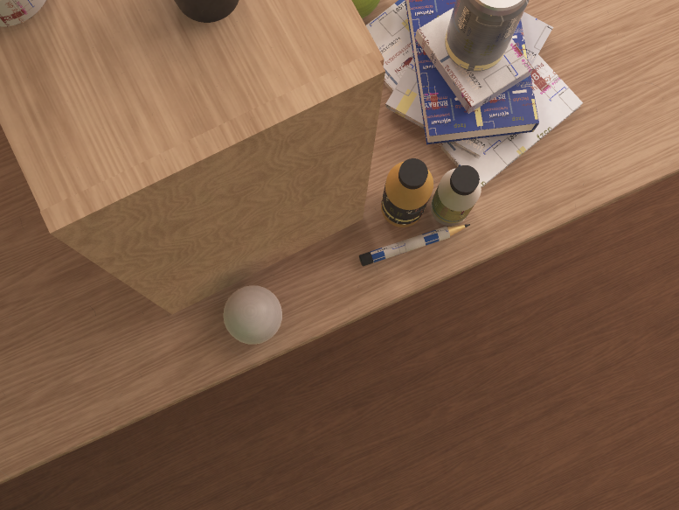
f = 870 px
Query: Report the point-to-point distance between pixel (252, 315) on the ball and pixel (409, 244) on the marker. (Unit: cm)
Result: The distance is about 20.6 cm.
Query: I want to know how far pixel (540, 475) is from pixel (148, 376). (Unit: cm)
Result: Somewhere around 98.3 cm.
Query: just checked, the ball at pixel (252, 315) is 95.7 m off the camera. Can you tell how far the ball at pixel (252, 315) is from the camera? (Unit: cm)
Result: I think there's been a mix-up: it looks like 95.7 cm, not 95.7 m.
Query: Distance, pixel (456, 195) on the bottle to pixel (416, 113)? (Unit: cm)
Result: approx 15.2 cm
